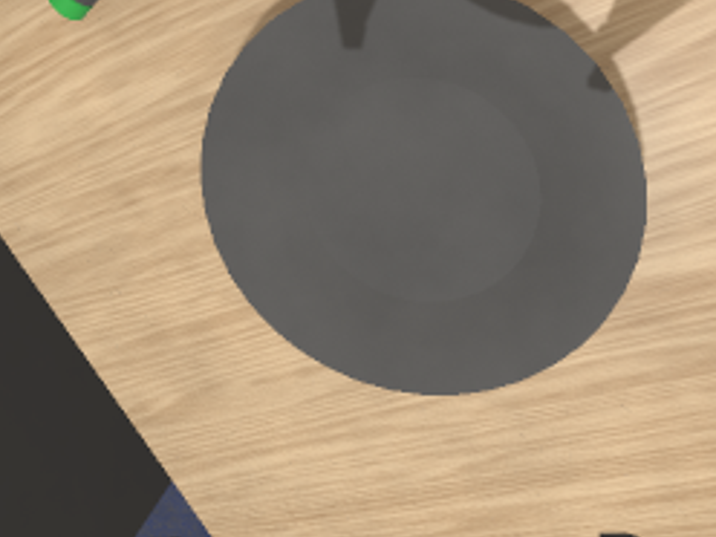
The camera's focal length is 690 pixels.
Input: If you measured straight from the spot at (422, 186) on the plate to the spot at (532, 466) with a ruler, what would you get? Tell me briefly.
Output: My estimate is 16cm.
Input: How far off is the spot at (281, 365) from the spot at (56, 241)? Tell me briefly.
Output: They're about 12.9cm apart.
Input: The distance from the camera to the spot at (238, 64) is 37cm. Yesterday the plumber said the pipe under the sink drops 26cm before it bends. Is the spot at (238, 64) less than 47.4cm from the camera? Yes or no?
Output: yes
